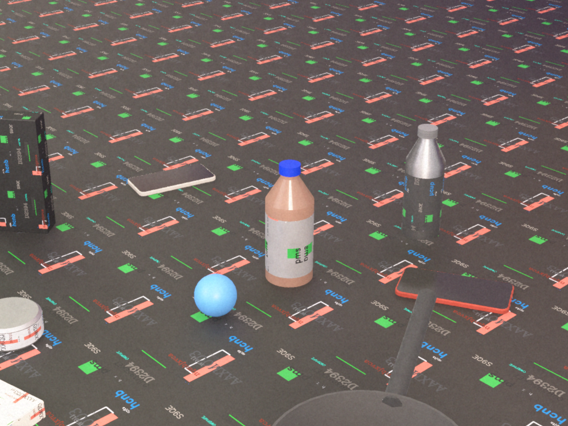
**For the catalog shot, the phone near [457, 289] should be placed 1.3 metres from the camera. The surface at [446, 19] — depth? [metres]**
2.67

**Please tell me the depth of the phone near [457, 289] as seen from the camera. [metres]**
1.39

